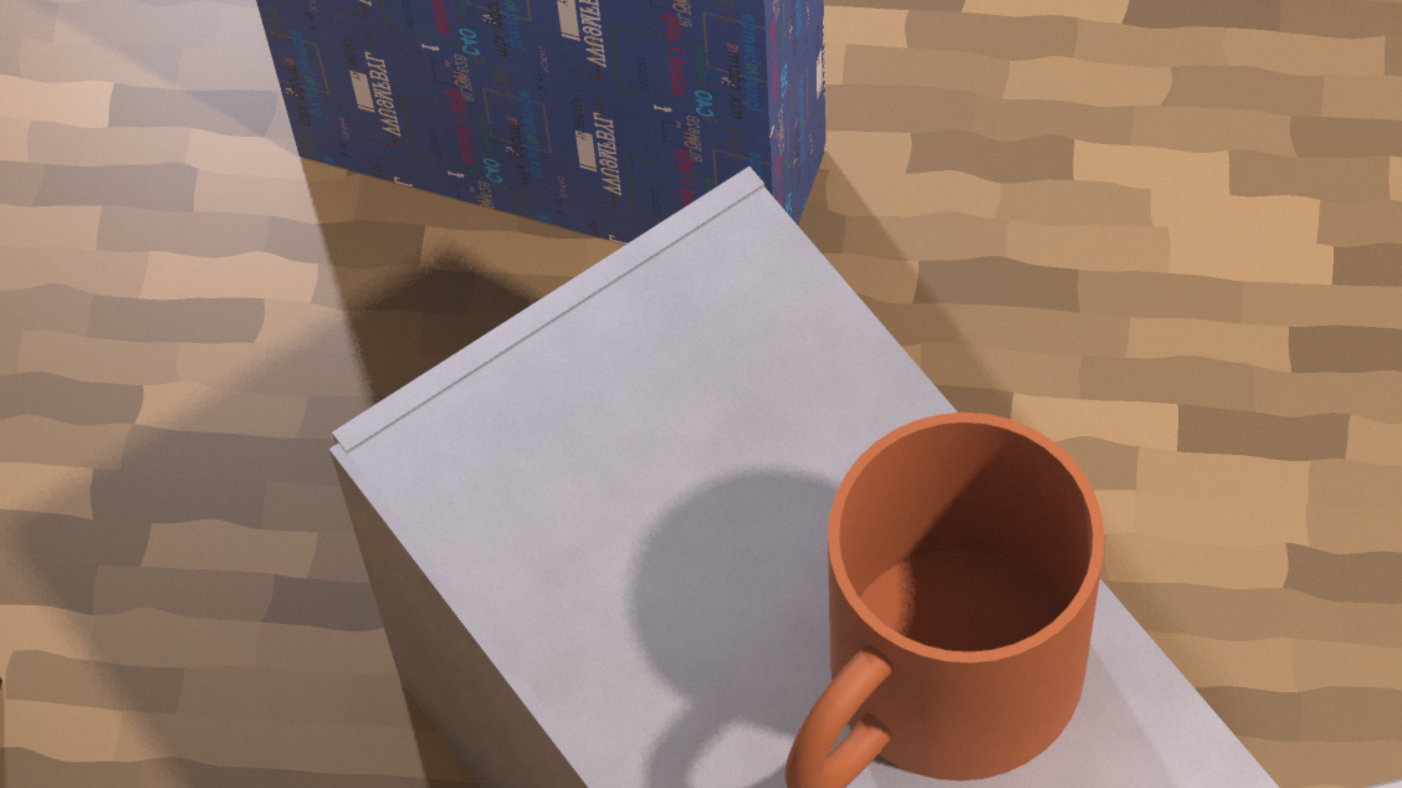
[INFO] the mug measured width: 7.1 cm
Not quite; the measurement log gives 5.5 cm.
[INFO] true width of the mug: 5.5 cm
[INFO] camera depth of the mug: 77 cm
